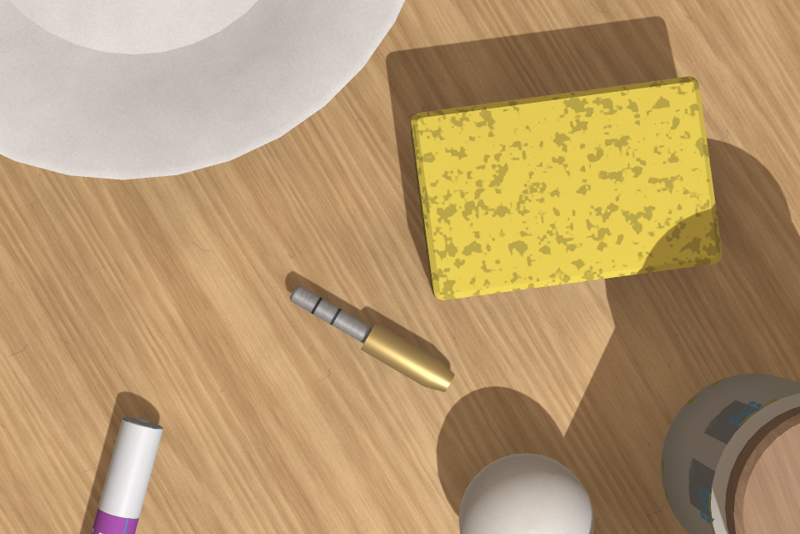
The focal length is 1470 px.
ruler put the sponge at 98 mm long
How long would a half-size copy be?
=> 49 mm.
